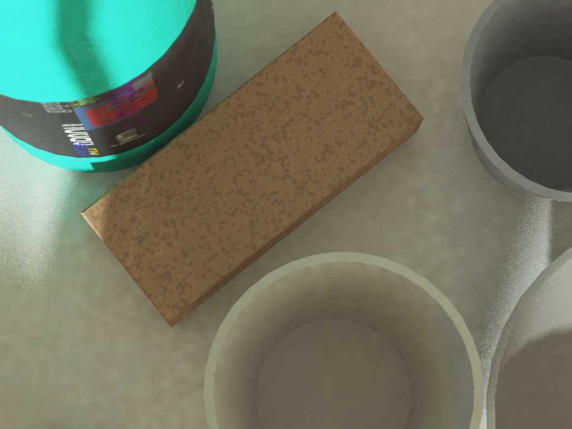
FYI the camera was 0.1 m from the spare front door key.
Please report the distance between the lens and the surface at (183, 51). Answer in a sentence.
The scene depth at the surface at (183, 51) is 0.59 m.
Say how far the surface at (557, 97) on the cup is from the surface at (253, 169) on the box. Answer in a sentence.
Taking depth into account, the surface at (557, 97) on the cup and the surface at (253, 169) on the box are 0.118 m apart.
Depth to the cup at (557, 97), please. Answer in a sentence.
Relative to the camera, the cup at (557, 97) sits at a depth of 0.717 m.
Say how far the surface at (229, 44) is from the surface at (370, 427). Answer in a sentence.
Measured point to point, the surface at (229, 44) and the surface at (370, 427) are 0.147 m apart.
